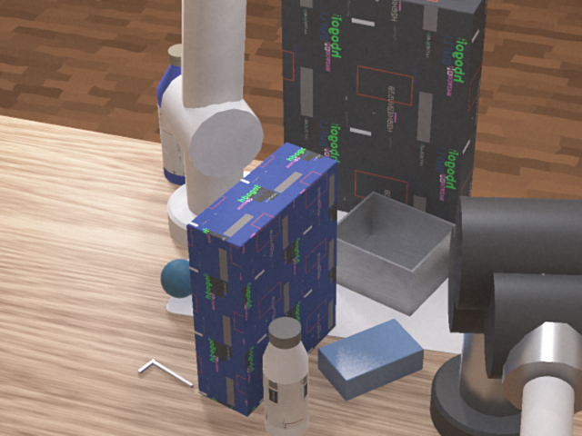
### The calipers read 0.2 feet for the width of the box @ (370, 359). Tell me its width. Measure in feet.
0.2 feet.

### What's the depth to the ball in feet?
4.9 feet.

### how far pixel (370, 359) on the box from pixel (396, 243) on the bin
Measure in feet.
0.8 feet.

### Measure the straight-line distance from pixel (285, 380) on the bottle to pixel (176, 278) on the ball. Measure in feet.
0.8 feet.

